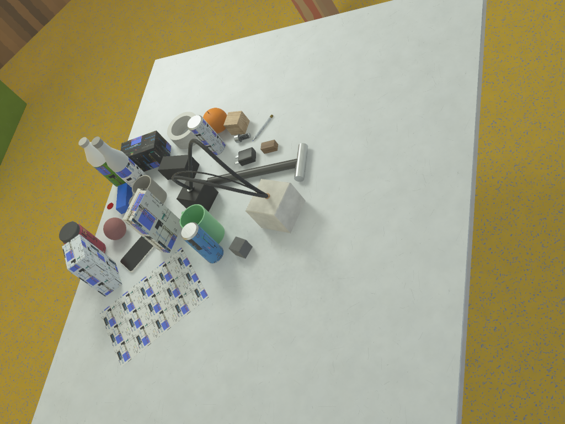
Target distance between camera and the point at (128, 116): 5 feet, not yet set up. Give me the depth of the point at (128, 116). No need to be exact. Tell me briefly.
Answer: Estimated at 13 feet.
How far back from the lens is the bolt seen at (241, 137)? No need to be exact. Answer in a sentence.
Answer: That's 7 feet.
